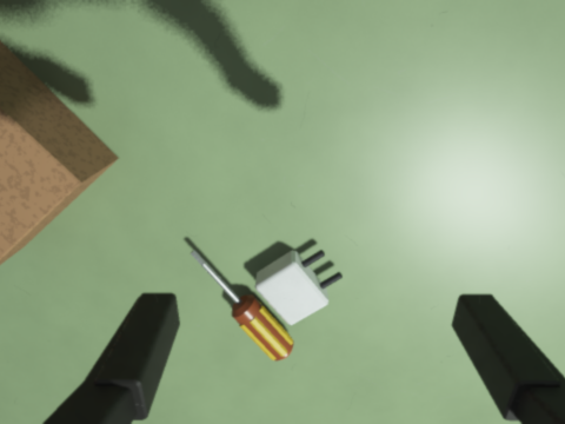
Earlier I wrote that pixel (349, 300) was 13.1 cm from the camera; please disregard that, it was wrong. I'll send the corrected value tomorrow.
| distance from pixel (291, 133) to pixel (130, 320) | 13.8 cm. |
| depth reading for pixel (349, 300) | 25.1 cm. |
